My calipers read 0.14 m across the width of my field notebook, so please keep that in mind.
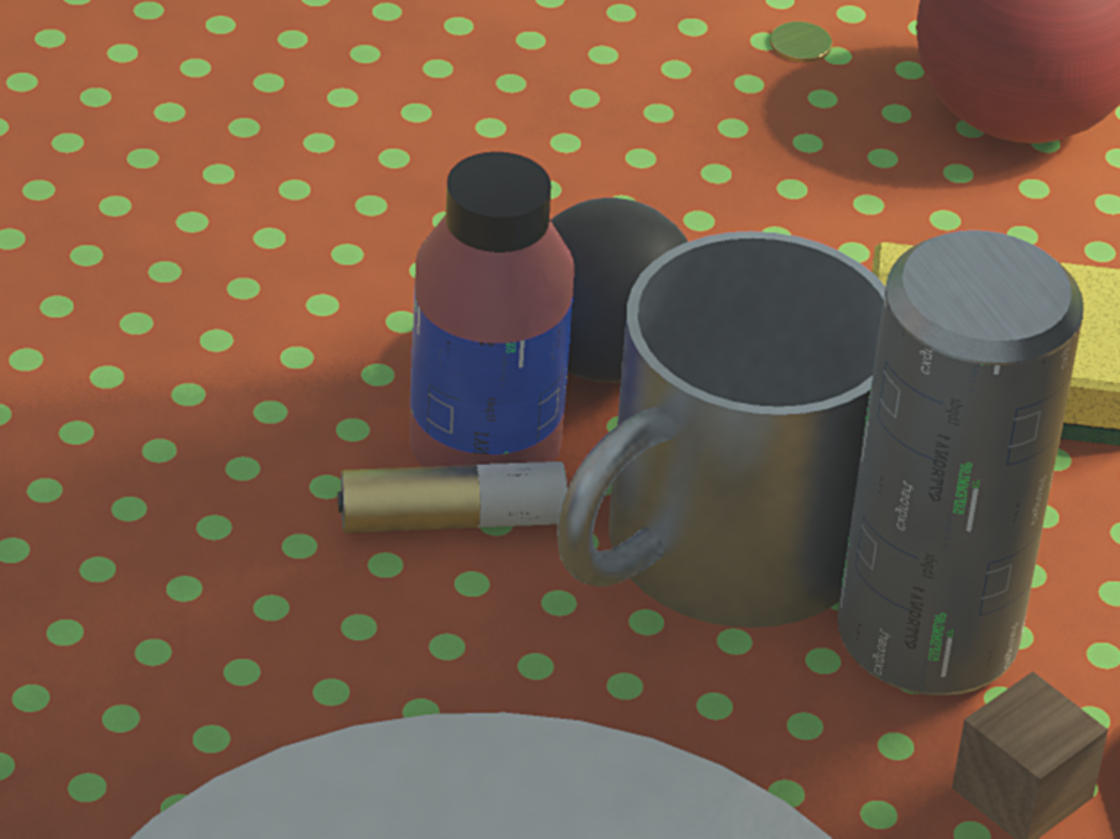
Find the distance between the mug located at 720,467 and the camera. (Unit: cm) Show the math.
True size ≈ 7.0 cm
Edges: (618, 410), (861, 445)
Apparent size = √((861 - 618)² + (445 - 410)²) = 246 px
Focal length ≈ 3530 px
Distance = focal length · true size / apparent size = 3530 · 7.0 / 246 = 100.4 cm
